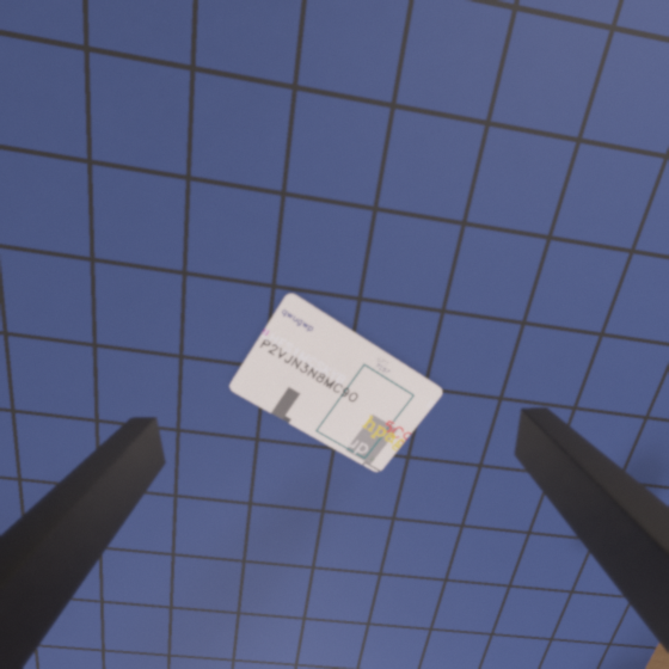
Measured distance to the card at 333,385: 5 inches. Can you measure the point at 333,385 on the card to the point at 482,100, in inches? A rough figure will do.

4

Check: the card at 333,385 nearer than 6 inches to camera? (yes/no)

yes

